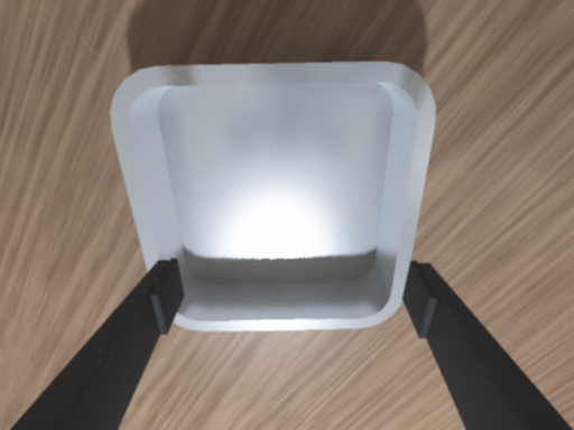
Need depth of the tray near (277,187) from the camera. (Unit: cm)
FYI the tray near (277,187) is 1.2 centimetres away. Roughly 18.4 centimetres. The 1.2 centimetres figure must have the wrong number or unit.
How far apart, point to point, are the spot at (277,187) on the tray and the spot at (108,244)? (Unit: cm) I'd say 11.7 centimetres.
